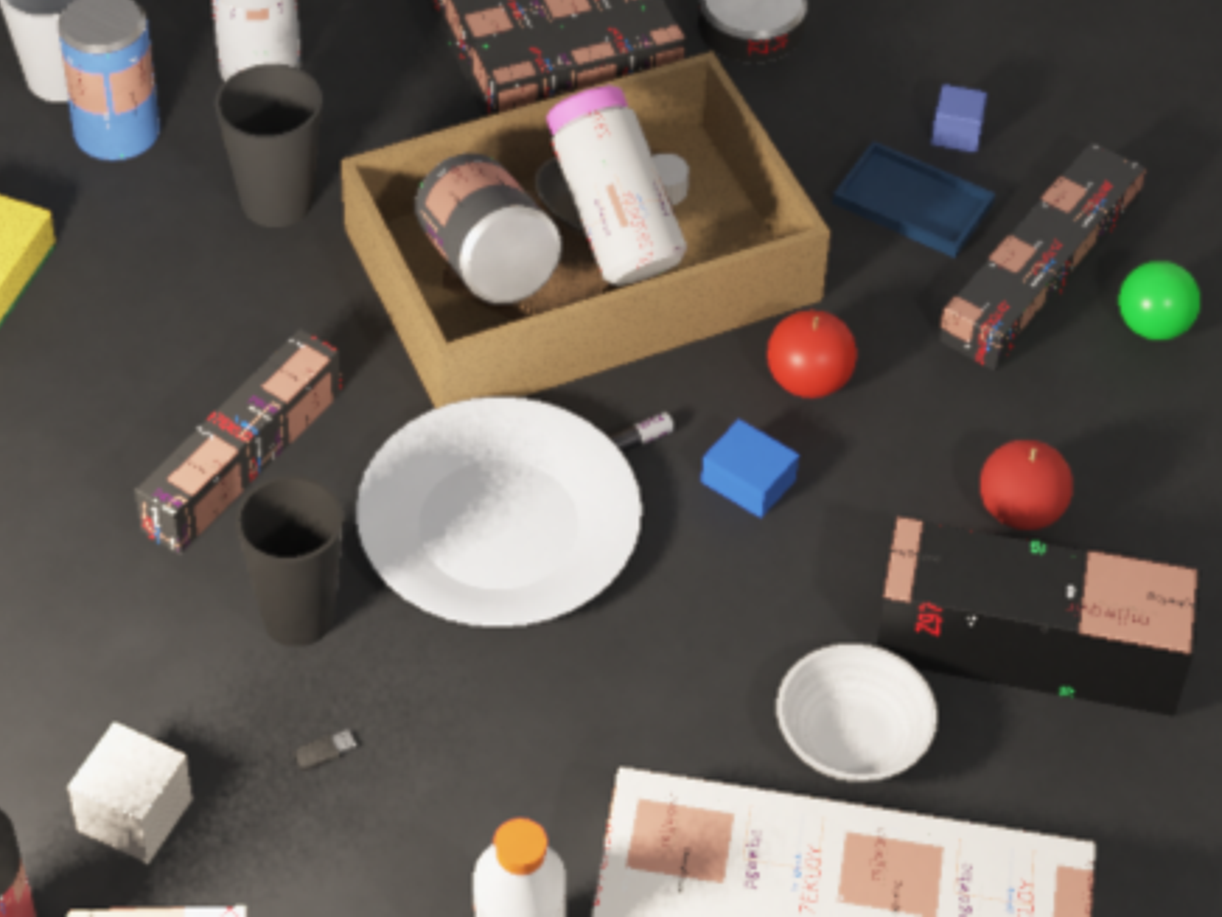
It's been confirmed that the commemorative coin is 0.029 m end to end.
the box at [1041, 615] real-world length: 0.19 m
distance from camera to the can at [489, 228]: 2.03 m
